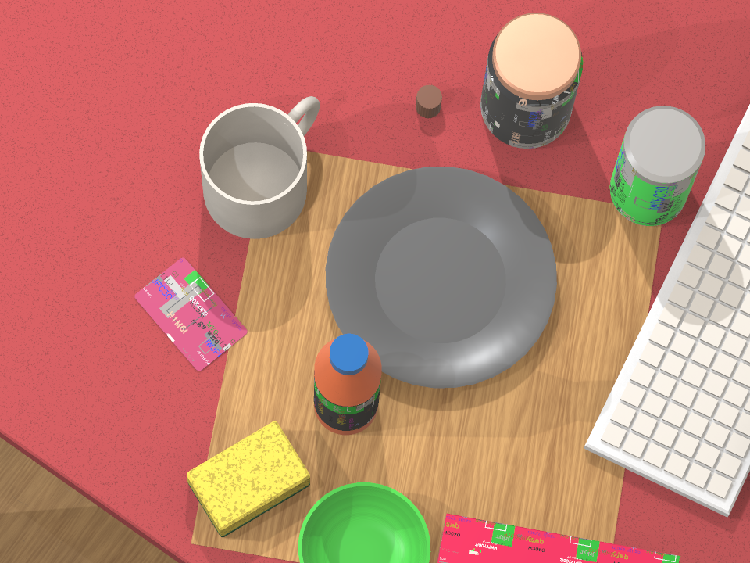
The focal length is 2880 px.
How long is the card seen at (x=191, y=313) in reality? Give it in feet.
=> Along its longest axis, the card seen at (x=191, y=313) measures 0.3 feet.
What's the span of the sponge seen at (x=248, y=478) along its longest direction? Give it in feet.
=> The span of the sponge seen at (x=248, y=478) along its longest direction is 0.3 feet.
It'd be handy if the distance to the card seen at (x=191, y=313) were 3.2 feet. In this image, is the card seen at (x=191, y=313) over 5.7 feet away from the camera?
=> Yes.
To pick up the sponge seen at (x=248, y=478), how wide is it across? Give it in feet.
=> Edge to edge, the sponge seen at (x=248, y=478) spans 0.2 feet.
